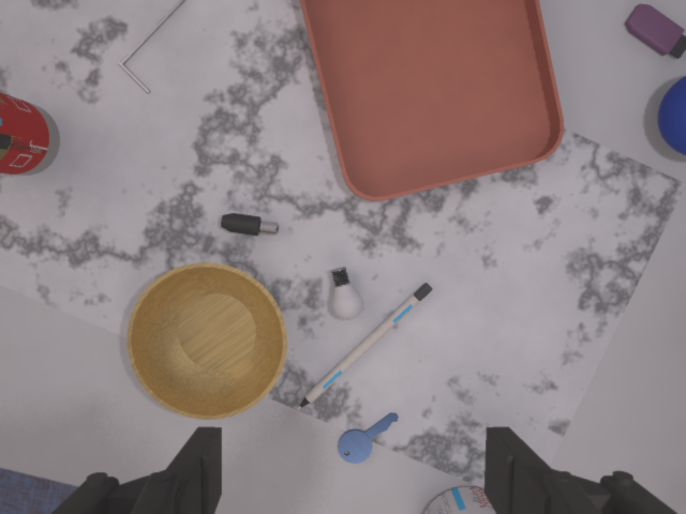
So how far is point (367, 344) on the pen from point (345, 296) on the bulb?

4.2 cm

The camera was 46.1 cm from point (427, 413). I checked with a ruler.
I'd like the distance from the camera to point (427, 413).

46.1 cm

